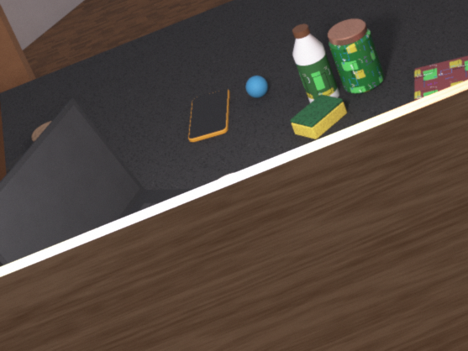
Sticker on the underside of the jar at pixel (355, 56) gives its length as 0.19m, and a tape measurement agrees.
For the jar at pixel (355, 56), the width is 0.11m.
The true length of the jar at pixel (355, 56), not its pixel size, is 0.19m.
